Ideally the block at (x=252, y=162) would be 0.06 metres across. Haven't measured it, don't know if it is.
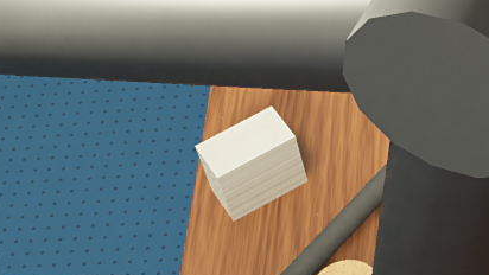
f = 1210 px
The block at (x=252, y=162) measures 0.1 metres across.
